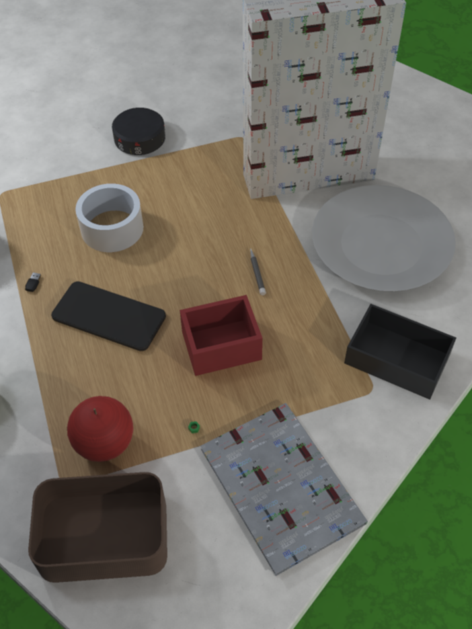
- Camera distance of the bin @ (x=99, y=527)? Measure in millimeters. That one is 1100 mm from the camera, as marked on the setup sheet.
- 1100 mm
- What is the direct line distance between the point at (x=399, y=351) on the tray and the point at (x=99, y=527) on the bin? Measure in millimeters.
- 541 mm
